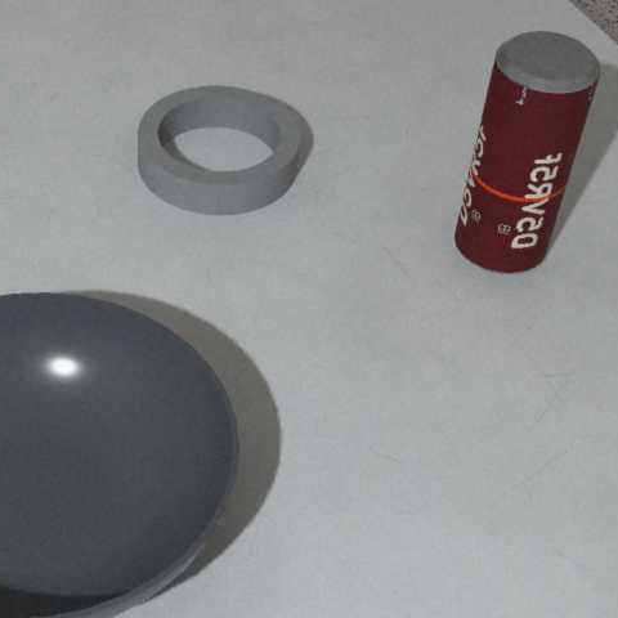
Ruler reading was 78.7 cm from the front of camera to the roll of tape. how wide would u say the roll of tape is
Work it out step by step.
Depth = 78.7 cm (from the question)
Edges: (138, 149), (299, 149)
Size in pixels = 299 - 138 = 161 px
Focal length ~ 1290 px
Actual size = depth * size in pixels / focal length = 78.7 * 161 / 1290 = 9.8 cm
